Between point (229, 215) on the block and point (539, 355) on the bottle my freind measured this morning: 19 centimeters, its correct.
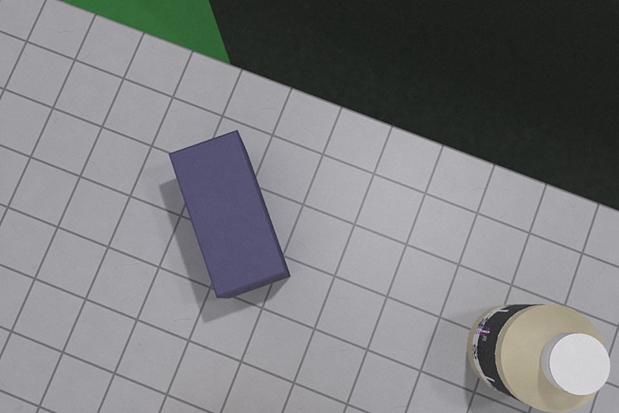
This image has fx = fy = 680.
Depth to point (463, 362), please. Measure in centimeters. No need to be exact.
46 centimeters from the camera.
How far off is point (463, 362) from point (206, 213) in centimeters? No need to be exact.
20 centimeters
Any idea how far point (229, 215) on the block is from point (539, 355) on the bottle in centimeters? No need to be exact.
From what you told me, 19 centimeters.
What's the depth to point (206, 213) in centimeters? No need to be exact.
That's 41 centimeters.
